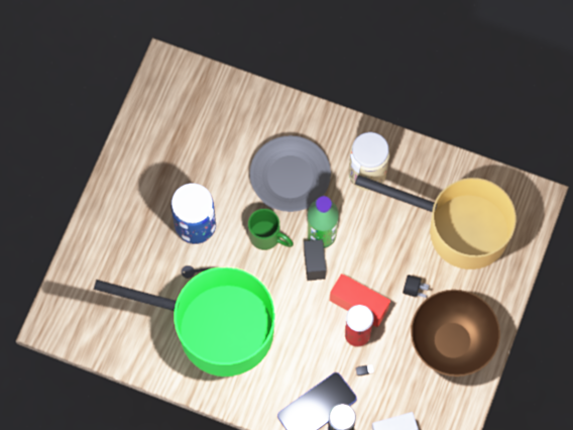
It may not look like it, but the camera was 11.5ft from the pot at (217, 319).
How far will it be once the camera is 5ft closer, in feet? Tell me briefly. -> That would be 6.5ft.
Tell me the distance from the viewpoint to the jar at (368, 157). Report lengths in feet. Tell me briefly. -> Seen from the camera, the jar at (368, 157) lies at a depth of 11.4ft.
